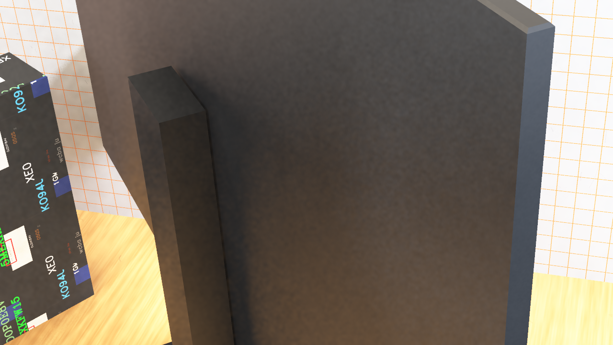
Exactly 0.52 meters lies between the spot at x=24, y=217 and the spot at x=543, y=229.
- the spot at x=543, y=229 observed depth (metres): 1.082
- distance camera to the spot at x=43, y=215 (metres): 1.034
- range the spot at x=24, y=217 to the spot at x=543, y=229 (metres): 0.52
